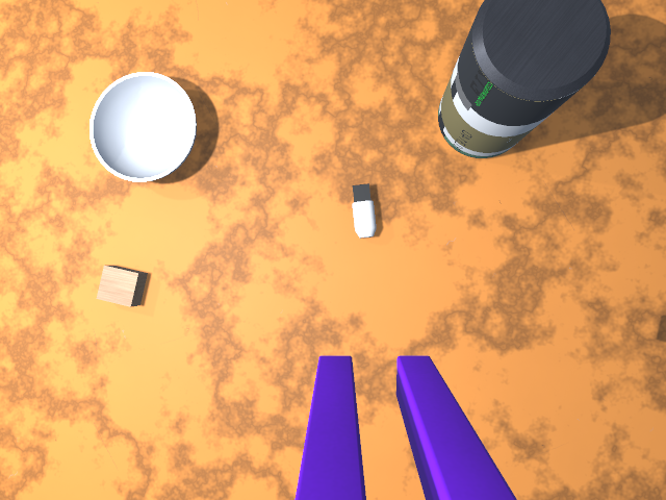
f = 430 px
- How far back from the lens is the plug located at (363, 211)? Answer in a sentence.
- The z-distance from the camera to the plug located at (363, 211) is 324 millimetres.
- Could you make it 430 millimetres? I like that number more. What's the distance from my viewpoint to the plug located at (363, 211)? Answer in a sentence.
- The plug located at (363, 211) has a depth from the camera of 324 millimetres.
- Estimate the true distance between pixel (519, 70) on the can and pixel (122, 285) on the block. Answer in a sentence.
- Measured point to point, pixel (519, 70) on the can and pixel (122, 285) on the block are 307 millimetres apart.
